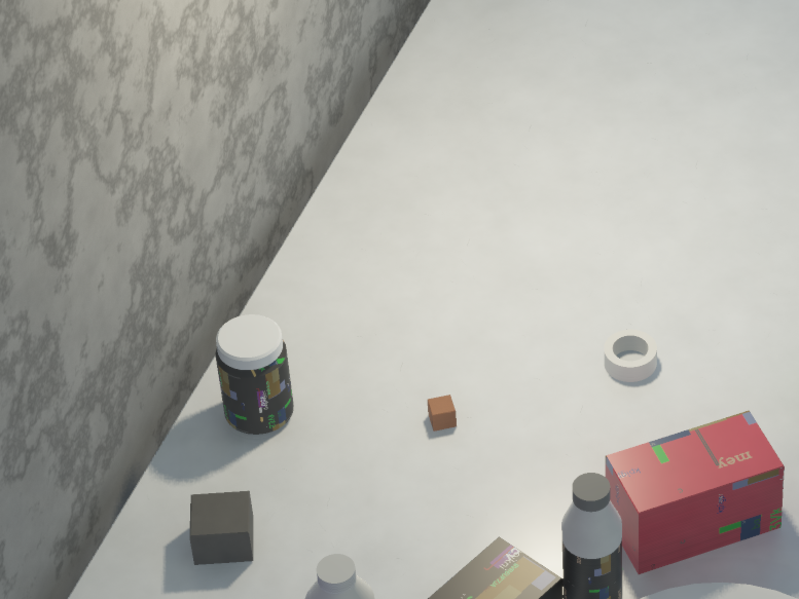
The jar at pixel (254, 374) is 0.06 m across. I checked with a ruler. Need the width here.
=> 0.06 m
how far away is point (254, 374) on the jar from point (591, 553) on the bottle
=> 0.36 m
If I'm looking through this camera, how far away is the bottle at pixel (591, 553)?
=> 2.24 m
